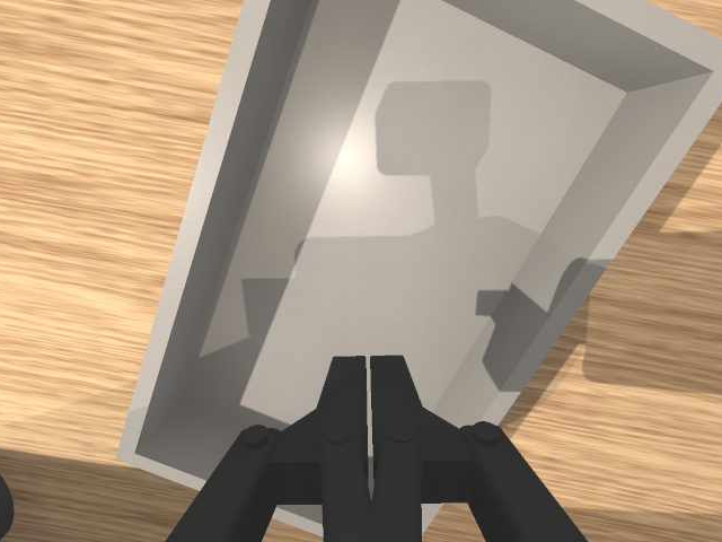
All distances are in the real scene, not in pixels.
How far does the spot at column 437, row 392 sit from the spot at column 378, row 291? 0.052 metres
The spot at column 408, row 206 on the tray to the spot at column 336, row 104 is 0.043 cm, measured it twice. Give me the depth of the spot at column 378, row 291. 0.146 metres
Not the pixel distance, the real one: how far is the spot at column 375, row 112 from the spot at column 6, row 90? 0.134 metres
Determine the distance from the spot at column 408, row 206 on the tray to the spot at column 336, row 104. About 0.043 metres, going by the photo. Is 0.043 cm a typo?
